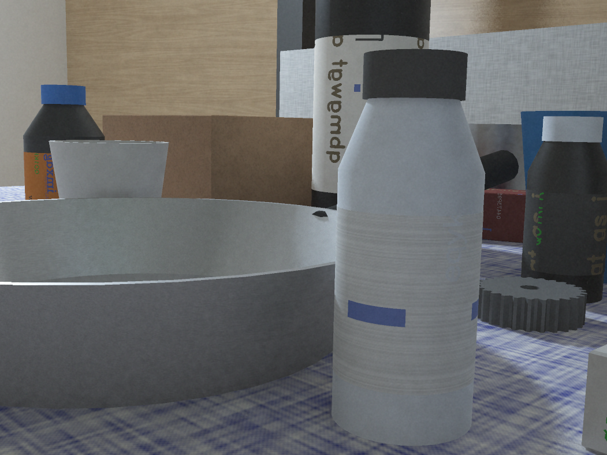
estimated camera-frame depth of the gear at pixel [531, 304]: 12.6 inches
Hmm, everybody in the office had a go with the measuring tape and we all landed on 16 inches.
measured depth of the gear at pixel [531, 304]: 16 inches
